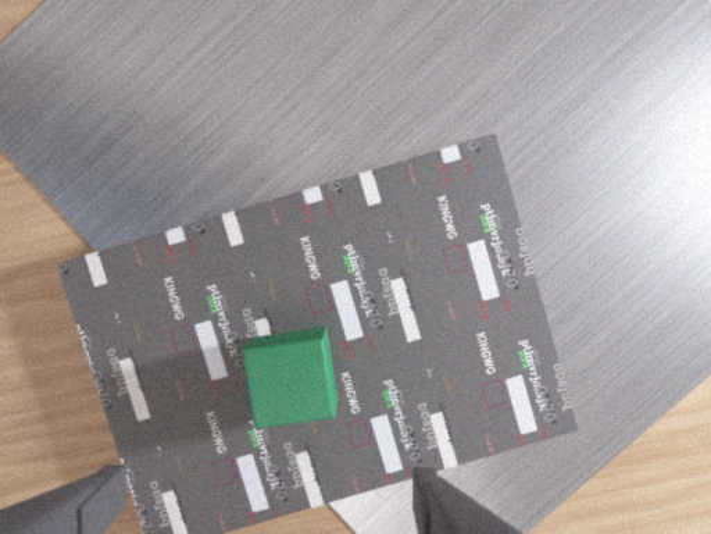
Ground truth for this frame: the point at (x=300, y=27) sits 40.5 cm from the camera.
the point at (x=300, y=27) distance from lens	40.5 cm
